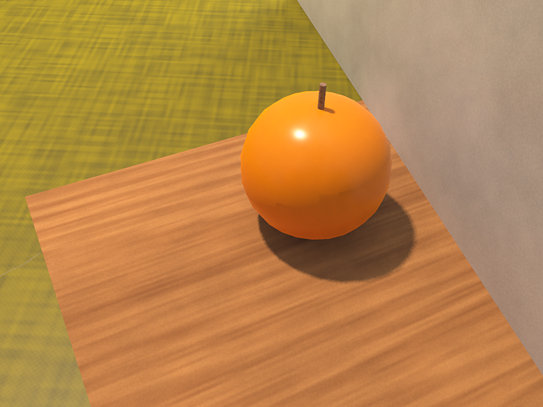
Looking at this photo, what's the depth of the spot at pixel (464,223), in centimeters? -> The camera sees the spot at pixel (464,223) at a depth of 24.3cm.
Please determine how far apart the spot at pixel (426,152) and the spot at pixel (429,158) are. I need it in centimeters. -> The vector from the spot at pixel (426,152) to the spot at pixel (429,158) has a length of 0.3cm.
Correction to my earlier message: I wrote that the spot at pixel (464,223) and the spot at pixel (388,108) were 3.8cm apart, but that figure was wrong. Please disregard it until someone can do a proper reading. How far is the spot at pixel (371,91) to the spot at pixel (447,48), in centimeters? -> The direct distance between the spot at pixel (371,91) and the spot at pixel (447,48) works out to 8.1cm.
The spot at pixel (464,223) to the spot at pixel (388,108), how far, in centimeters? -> A string stretched from the spot at pixel (464,223) to the spot at pixel (388,108) would measure 7.9cm.
